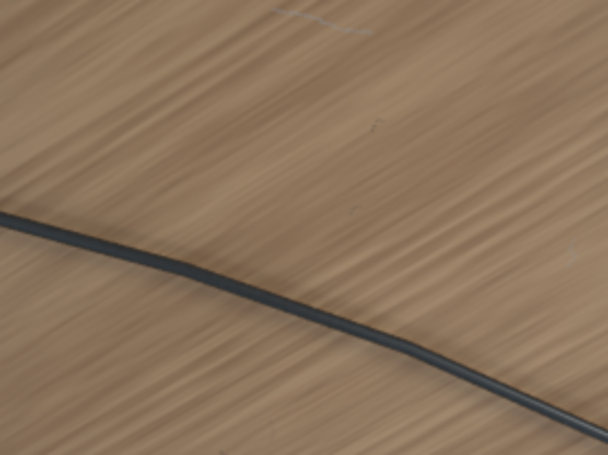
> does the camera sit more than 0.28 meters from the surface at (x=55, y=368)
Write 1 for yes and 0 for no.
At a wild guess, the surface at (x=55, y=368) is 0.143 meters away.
0
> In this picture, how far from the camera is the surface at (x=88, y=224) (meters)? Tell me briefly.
Around 0.177 meters.
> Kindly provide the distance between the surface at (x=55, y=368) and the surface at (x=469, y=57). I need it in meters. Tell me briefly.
Just about 0.112 meters.
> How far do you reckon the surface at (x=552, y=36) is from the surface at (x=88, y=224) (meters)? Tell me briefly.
The distance is about 0.104 meters.
